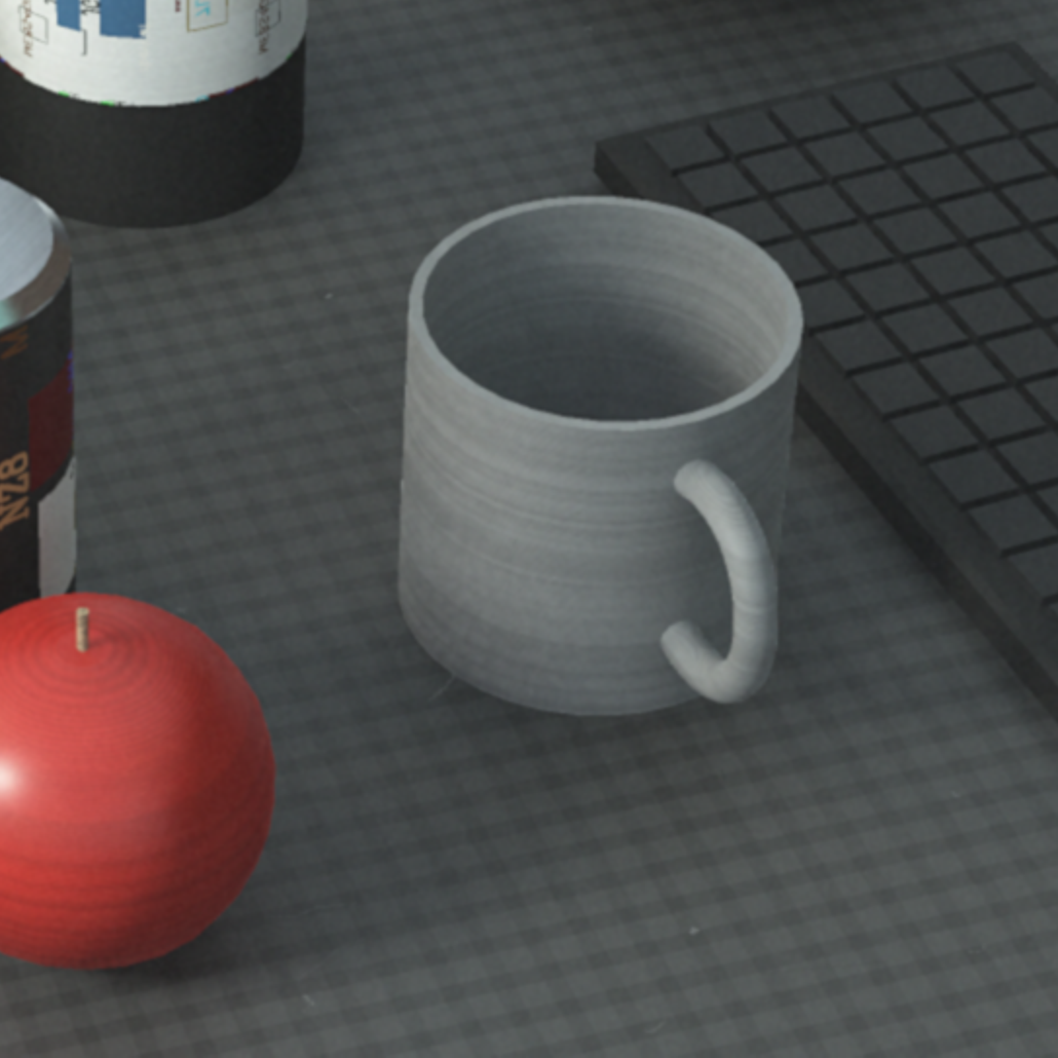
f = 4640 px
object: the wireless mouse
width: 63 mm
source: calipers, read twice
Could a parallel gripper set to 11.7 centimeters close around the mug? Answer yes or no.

Yes.

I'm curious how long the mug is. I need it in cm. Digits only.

12.4

